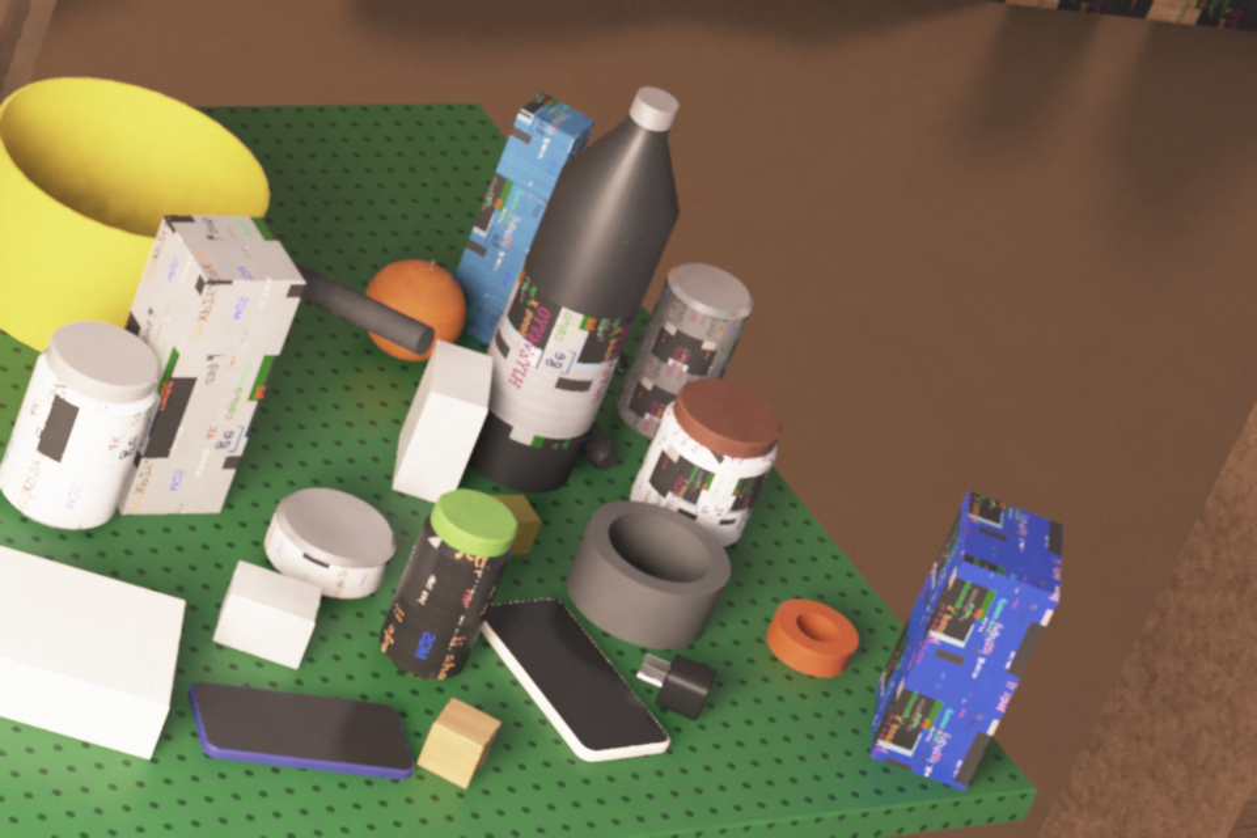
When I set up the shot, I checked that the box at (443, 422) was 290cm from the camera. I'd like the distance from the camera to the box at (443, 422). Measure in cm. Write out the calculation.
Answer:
Distance from the camera ≈ 290.0 cm (given)
Answer: 290.0 cm
